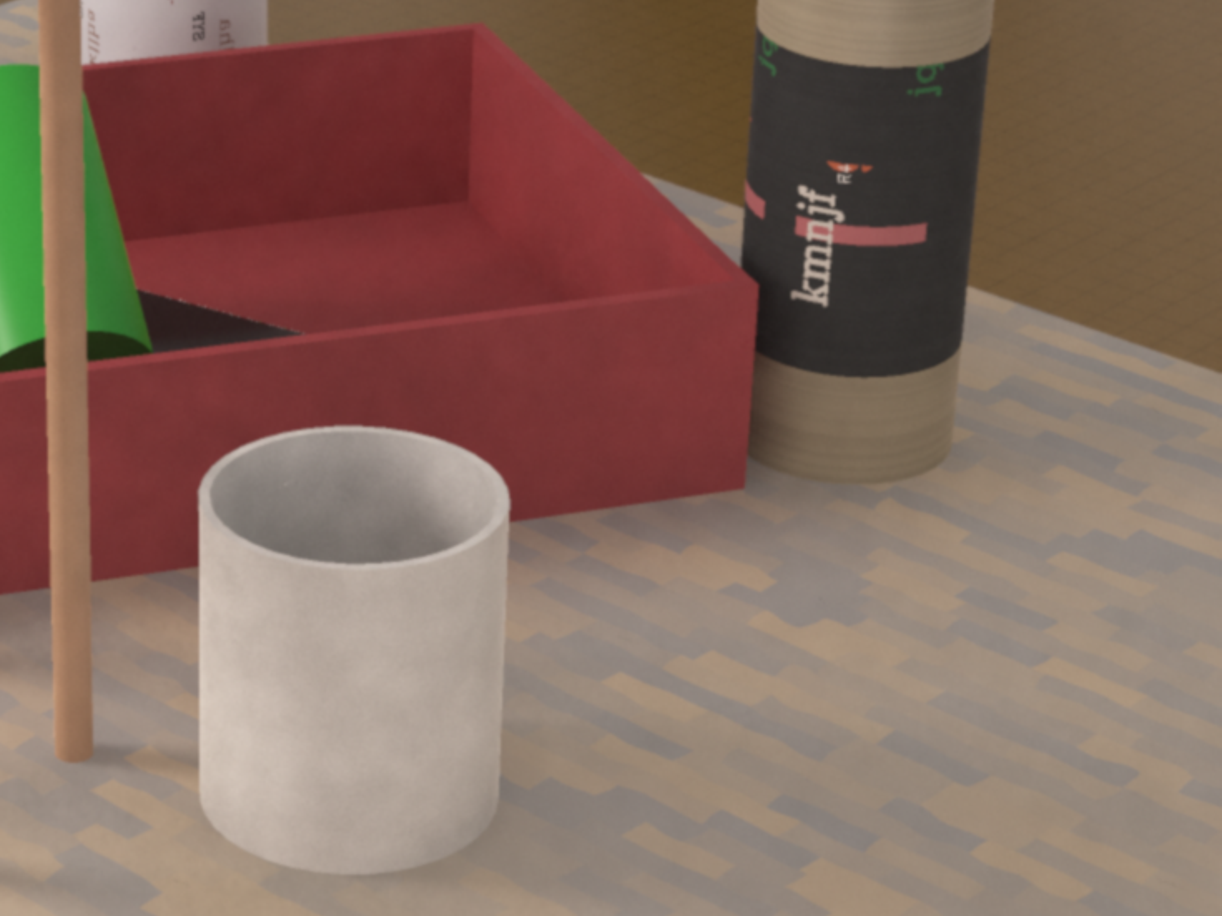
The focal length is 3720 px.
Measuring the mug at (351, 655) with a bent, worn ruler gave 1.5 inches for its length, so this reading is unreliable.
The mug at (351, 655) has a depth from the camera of 39.7 inches.
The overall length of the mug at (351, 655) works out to 5.1 inches.
